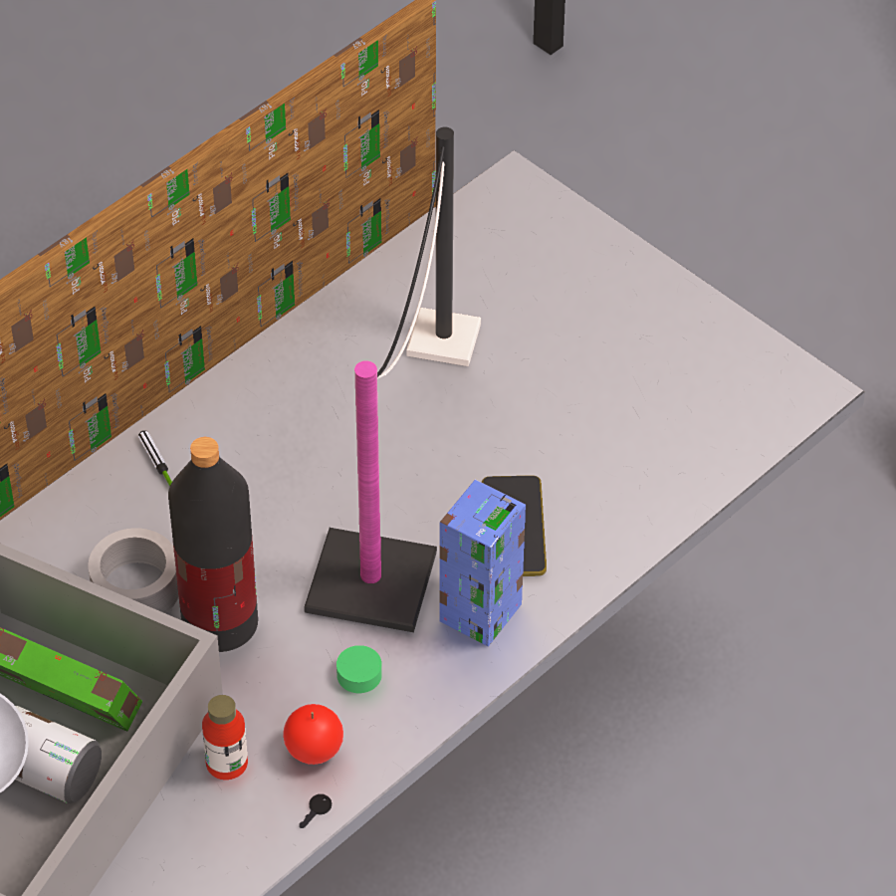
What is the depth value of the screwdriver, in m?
3.61
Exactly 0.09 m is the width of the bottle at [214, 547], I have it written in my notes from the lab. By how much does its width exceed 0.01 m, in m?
0.08
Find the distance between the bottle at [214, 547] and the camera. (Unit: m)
3.39
